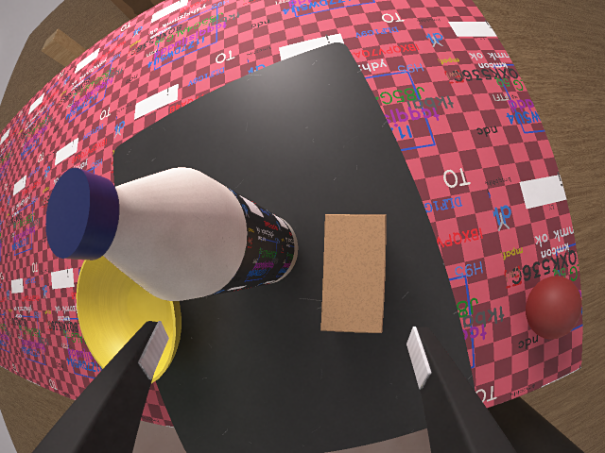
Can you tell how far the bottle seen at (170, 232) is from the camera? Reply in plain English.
It's about 10.1 cm away.
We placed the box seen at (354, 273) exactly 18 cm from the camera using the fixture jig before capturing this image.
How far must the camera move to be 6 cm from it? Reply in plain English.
Going by the figure you gave, it's 12 cm.
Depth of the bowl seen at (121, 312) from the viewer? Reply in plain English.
28.4 cm from the camera.
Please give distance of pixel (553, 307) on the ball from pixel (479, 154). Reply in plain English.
Straight line: 15.5 cm.
